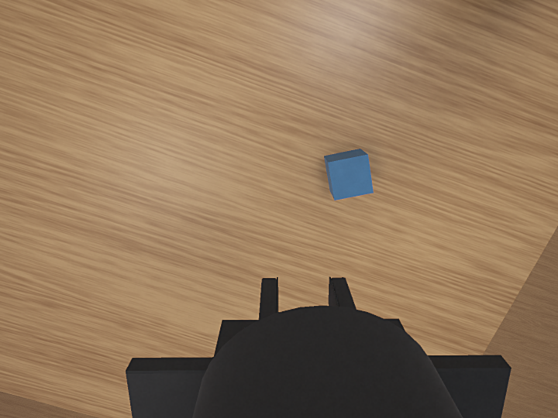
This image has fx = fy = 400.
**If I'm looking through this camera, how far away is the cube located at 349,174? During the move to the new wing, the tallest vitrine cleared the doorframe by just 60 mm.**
435 mm

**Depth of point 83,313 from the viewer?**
535 mm

